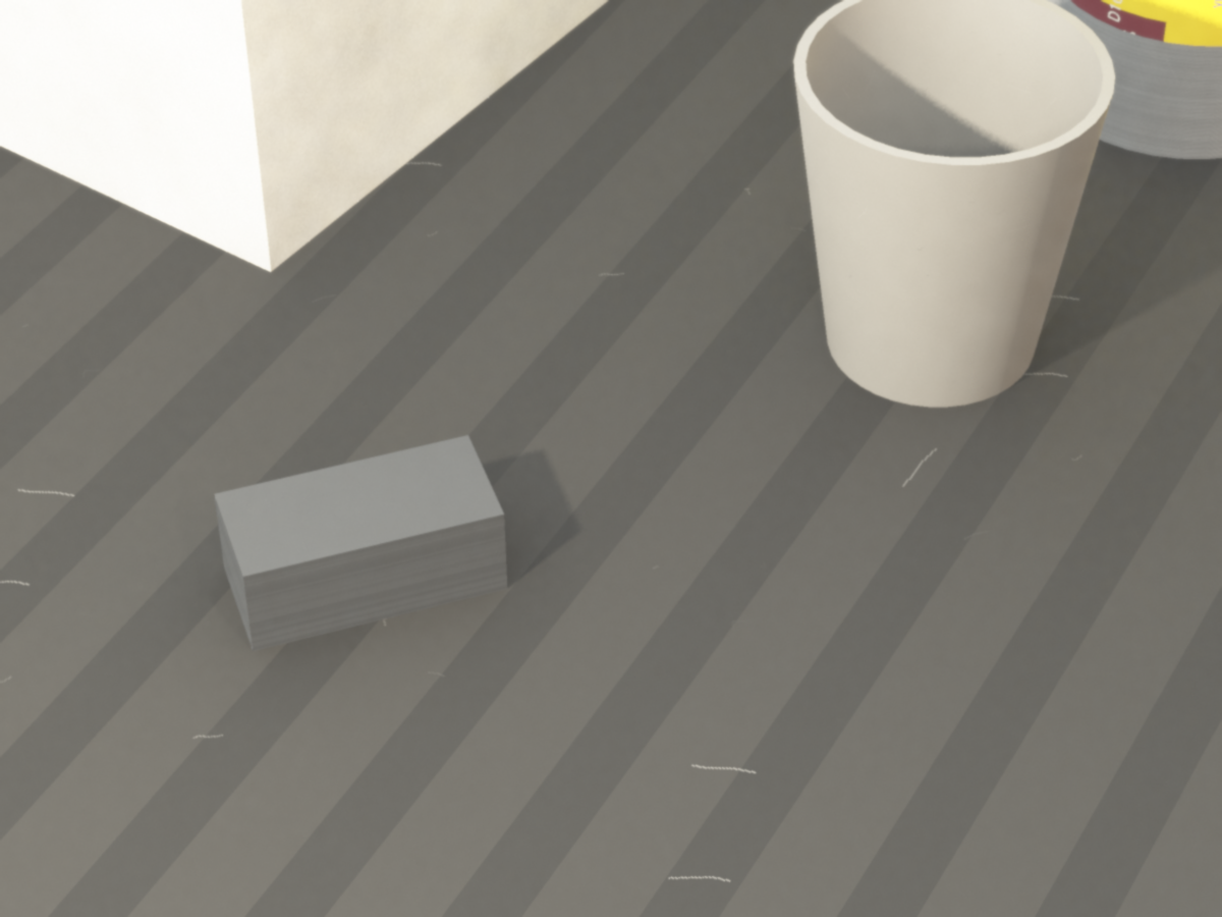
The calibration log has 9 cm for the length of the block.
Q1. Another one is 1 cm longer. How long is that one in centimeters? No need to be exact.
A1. 10 cm

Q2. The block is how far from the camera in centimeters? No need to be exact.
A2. 92 cm

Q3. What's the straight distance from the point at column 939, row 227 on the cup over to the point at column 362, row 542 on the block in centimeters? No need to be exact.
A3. 21 cm

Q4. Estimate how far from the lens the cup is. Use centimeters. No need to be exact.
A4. 95 cm

